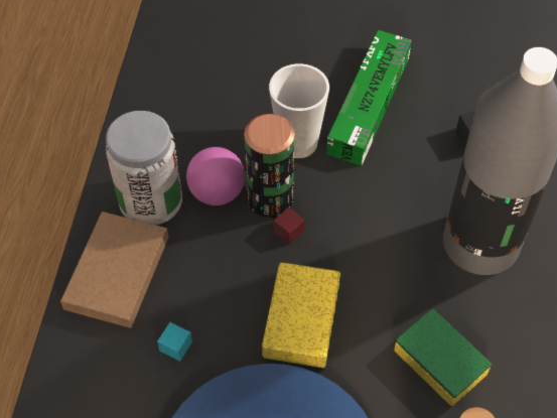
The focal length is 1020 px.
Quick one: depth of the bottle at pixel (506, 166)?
In camera coordinates, the bottle at pixel (506, 166) has a depth of 0.96m.
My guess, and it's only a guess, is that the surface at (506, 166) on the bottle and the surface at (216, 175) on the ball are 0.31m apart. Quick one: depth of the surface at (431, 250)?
The surface at (431, 250) has a depth from the camera of 1.15m.
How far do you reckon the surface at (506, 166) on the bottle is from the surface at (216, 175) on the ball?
Taking depth into account, the surface at (506, 166) on the bottle and the surface at (216, 175) on the ball are 0.33m apart.
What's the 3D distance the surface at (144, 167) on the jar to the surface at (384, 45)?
Straight-line distance, the surface at (144, 167) on the jar to the surface at (384, 45): 0.37m.
